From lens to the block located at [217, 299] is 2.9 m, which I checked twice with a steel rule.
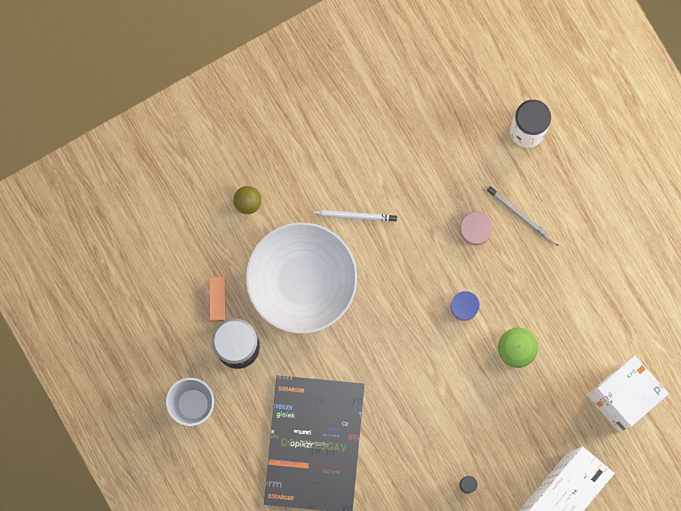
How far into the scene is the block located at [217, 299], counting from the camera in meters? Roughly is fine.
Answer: 2.9
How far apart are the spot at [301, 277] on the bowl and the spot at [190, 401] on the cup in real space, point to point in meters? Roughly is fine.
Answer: 0.2
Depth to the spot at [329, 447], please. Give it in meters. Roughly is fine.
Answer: 2.9
